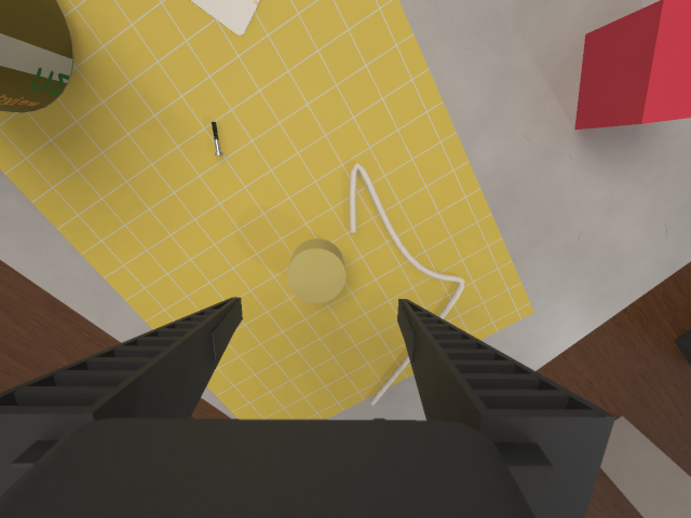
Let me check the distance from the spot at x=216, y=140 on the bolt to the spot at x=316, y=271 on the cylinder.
9.6 centimetres.
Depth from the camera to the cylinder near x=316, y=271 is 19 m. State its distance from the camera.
It looks closer to 19.3 centimetres, so I'd double-check that 19 m.
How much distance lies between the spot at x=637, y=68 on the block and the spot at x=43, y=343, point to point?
151.7 centimetres.
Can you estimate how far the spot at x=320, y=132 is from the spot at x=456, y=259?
12.4 centimetres.
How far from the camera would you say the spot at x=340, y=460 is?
4.3 centimetres.
